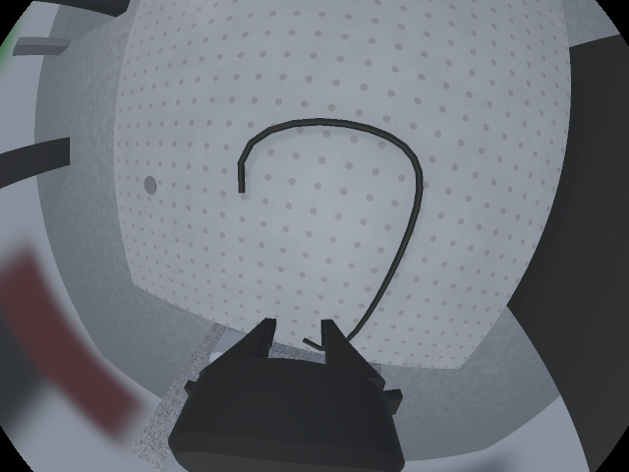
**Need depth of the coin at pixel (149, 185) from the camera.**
Somewhere near 22.6 centimetres.

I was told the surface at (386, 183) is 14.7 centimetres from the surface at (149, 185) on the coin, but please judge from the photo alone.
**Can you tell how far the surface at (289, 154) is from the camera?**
The camera is 19.2 centimetres from the surface at (289, 154).

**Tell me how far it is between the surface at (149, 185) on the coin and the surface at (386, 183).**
About 26.9 centimetres.

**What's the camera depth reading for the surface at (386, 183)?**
I'd say 18.8 centimetres.

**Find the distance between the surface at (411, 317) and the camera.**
The depth is 23.7 centimetres.

